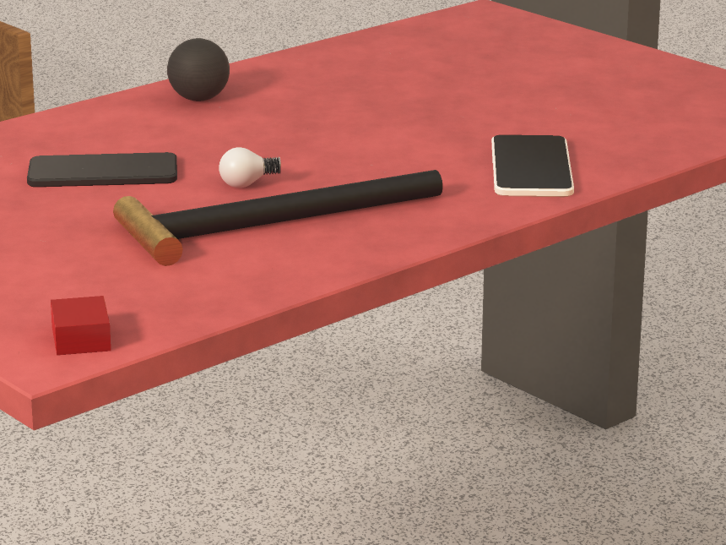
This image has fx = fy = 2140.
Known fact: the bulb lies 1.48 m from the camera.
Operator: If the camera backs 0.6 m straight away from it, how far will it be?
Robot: 2.08 m
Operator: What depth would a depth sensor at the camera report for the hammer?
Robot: 1.42 m
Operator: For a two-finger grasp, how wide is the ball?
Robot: 0.05 m
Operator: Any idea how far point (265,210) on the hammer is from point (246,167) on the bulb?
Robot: 0.07 m
